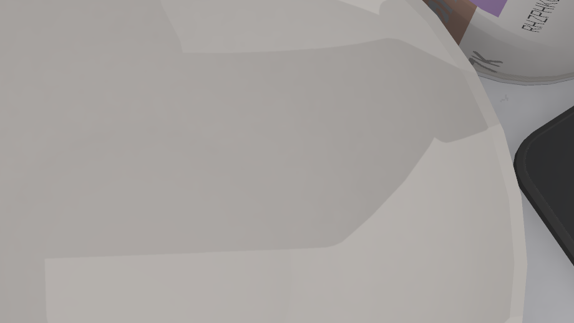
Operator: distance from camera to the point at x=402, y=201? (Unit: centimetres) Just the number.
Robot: 42.1
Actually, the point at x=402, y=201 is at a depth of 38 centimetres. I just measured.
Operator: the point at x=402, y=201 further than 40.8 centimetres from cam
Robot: no
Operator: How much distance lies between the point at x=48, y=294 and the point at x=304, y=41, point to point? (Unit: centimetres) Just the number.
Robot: 8.3
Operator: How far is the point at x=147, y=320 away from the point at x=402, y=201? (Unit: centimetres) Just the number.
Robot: 6.4
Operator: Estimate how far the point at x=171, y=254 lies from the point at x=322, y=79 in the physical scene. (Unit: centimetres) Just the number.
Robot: 5.3
